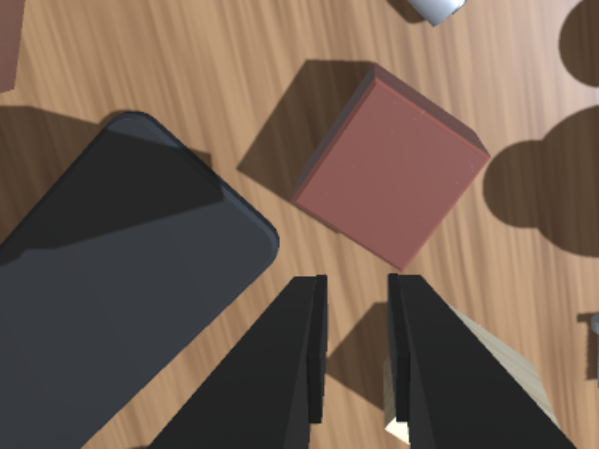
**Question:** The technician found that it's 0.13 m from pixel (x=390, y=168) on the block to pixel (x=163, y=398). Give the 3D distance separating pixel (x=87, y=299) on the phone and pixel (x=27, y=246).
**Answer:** 0.025 m

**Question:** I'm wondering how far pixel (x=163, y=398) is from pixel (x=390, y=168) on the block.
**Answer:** 0.13 m

